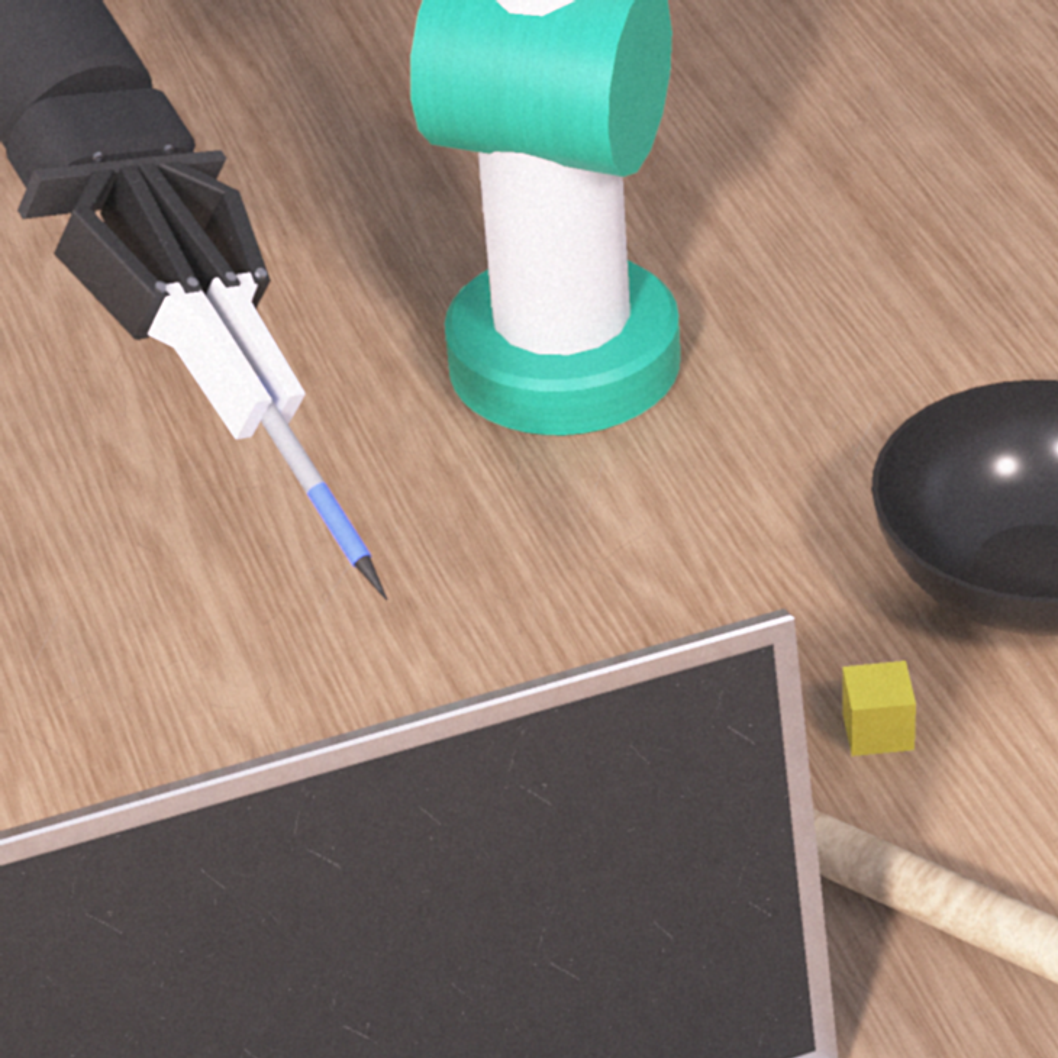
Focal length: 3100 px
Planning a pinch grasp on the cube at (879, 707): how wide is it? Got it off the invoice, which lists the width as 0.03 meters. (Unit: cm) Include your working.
Actual size ≈ 3.0 cm (as stated)
There's nothing to calculate: the width is 3.0 cm.
